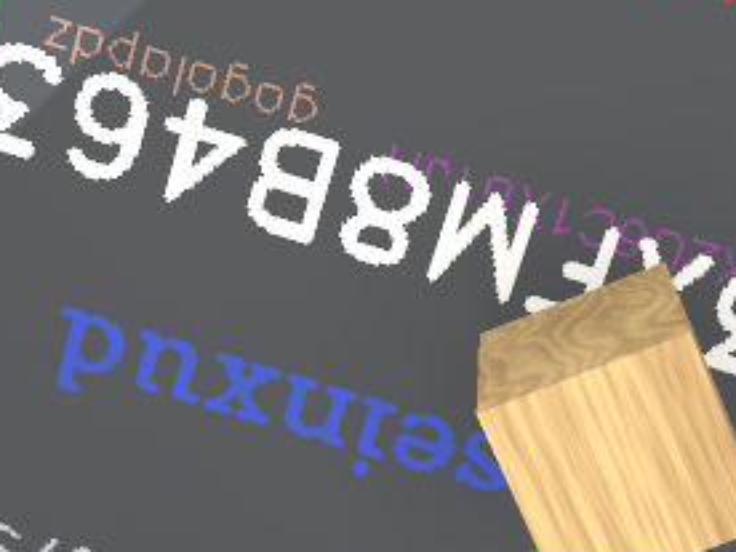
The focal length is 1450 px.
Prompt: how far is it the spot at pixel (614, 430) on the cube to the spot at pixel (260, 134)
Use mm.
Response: 83

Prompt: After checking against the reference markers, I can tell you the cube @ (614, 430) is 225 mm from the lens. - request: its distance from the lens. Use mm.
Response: 225

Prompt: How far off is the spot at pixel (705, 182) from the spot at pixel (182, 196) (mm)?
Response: 91

